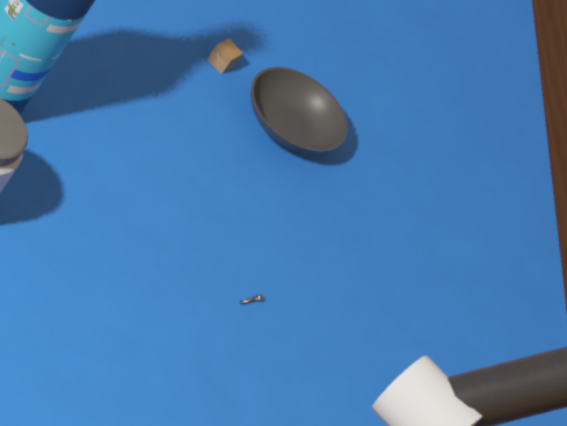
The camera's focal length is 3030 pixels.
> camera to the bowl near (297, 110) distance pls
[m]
Along the camera's viewing axis, the bowl near (297, 110) is 3 m out.
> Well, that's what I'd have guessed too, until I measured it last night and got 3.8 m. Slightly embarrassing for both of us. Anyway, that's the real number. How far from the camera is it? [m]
The bowl near (297, 110) is at a depth of 3.8 m.
